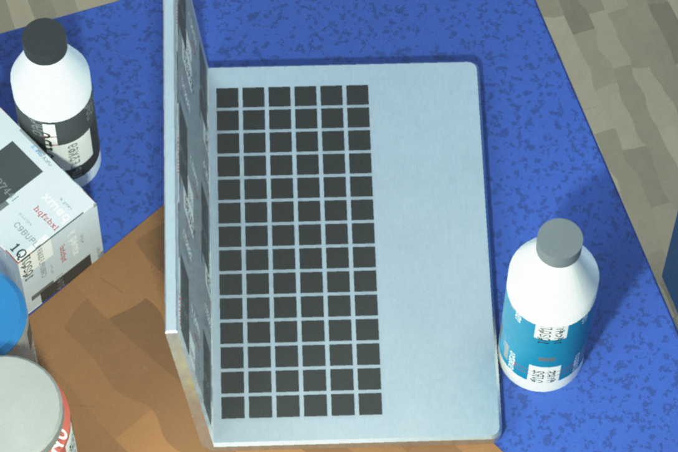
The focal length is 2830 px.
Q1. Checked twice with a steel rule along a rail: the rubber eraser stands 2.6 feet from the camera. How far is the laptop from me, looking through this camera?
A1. Around 7 feet

